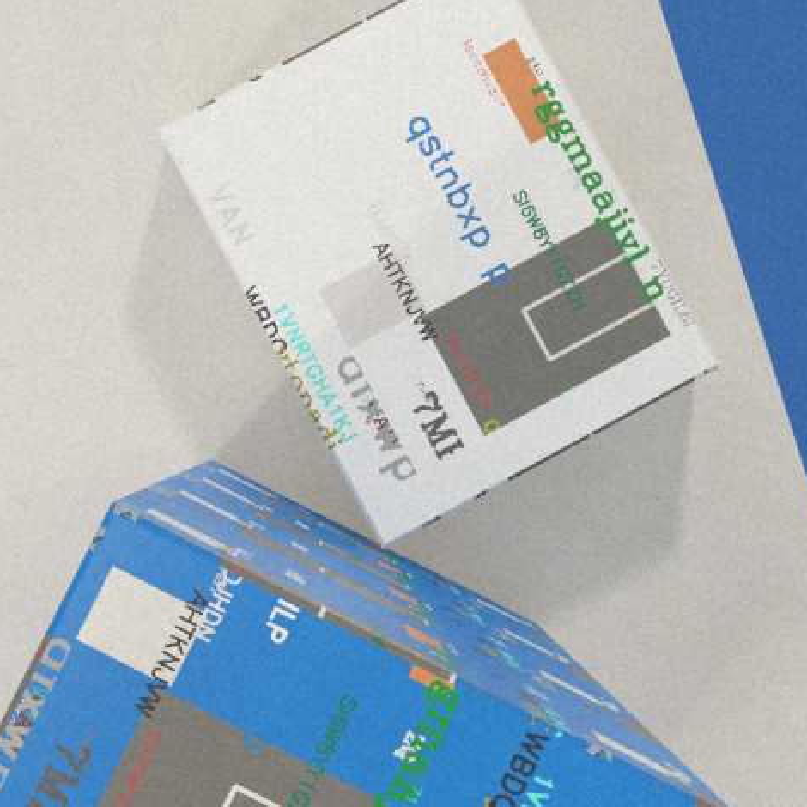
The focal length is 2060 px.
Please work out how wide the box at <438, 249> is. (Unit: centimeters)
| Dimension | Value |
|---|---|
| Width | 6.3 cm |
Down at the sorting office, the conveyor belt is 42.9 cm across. 6.3 cm
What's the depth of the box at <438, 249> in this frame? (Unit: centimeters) 34 cm.
